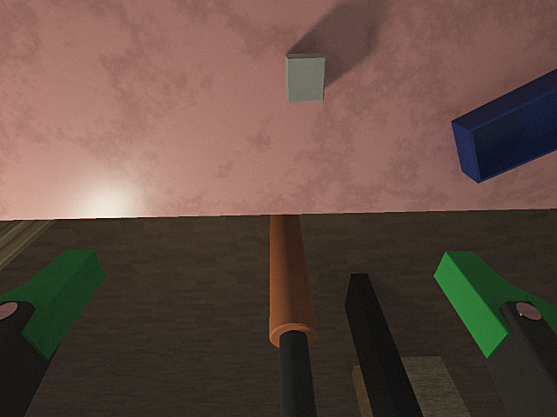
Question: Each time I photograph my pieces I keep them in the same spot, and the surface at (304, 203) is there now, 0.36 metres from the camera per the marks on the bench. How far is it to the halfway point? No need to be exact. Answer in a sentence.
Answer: It works out to 0.18 metres.

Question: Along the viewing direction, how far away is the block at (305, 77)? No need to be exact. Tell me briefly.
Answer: Depth: 0.24 metres.

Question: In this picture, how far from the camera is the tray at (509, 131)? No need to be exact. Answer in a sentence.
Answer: The camera is 0.31 metres from the tray at (509, 131).

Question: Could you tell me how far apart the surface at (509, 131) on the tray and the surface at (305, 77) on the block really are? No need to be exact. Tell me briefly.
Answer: 0.25 metres

